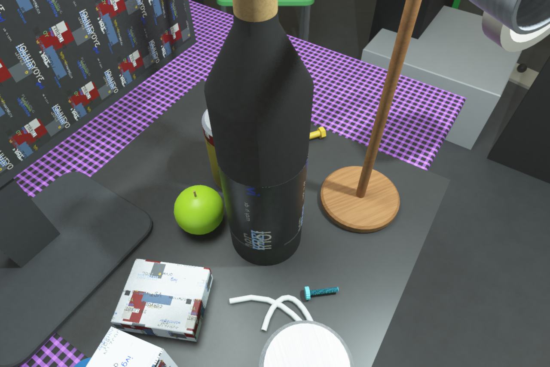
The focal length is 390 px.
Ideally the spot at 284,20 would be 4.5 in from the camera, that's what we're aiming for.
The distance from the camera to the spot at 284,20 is 97.7 in.
